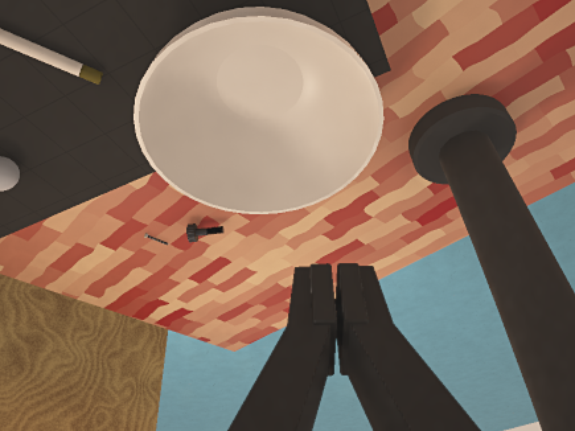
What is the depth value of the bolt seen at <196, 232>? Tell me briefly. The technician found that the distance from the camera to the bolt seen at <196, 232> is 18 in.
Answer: It's 18 in, as stated.
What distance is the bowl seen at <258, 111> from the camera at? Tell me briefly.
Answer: The depth is 14 in.
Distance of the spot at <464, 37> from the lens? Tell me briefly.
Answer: The depth is 12.6 in.
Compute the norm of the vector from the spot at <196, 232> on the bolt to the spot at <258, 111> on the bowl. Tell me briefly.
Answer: I get 6.3 in.
